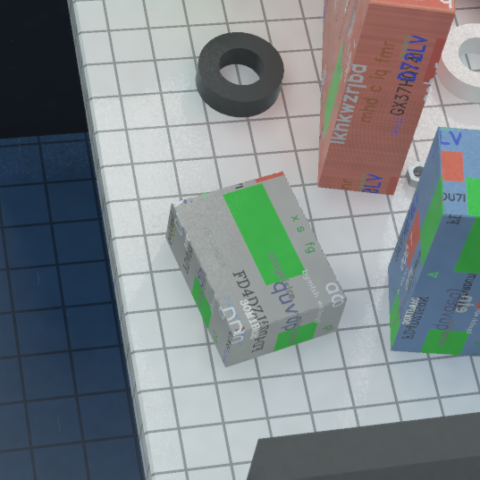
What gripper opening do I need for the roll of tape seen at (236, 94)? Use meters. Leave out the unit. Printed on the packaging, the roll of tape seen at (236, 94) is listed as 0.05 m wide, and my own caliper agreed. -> 0.05
